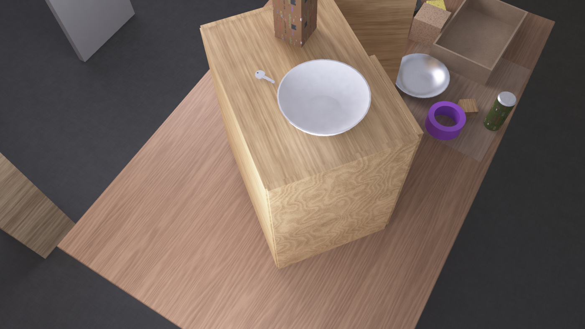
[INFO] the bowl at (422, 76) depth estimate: 159 cm
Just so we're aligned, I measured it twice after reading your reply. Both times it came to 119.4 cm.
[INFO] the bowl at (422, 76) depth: 119.4 cm
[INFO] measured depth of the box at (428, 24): 118.7 cm
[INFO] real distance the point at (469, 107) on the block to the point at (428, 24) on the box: 23.1 cm
